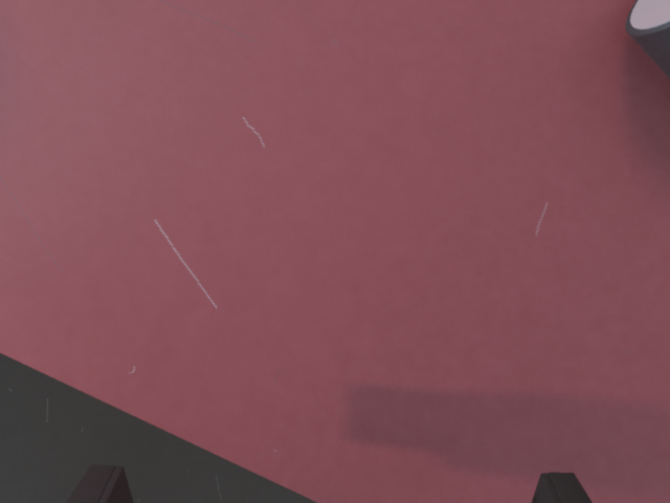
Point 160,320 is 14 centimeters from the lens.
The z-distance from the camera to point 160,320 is 14 centimeters.
